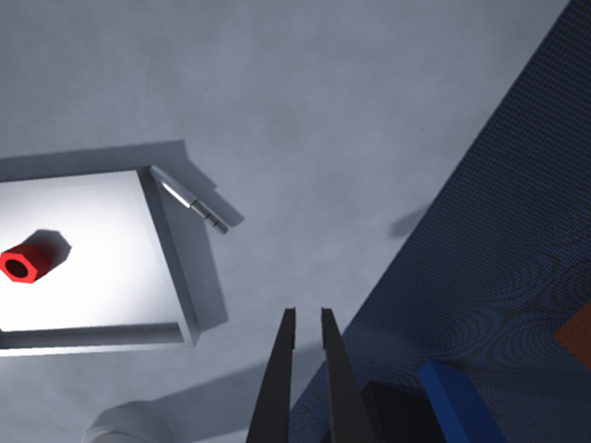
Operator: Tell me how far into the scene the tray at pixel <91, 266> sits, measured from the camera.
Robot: That's 8.1 in.
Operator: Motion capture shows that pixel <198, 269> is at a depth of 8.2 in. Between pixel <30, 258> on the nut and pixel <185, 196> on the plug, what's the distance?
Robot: It comes to 5.1 in.
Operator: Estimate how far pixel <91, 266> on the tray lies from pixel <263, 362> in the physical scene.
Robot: Straight line: 6.5 in.
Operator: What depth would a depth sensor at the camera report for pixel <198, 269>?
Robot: It's 8.2 in.
